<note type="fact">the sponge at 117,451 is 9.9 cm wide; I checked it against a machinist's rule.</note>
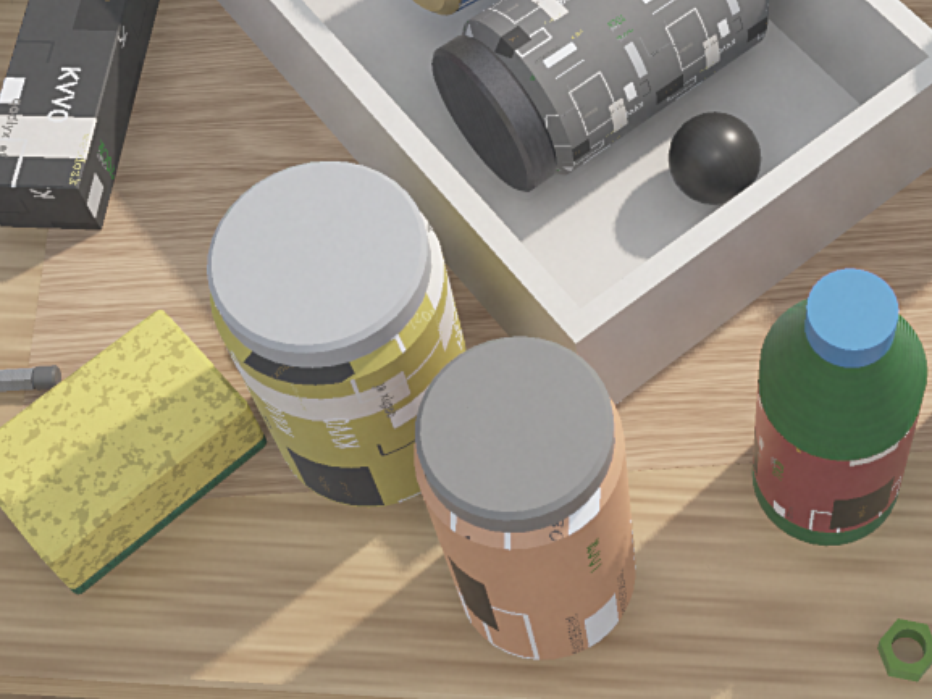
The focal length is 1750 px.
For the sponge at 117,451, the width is 9.9 cm.
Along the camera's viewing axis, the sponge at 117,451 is 72.1 cm out.
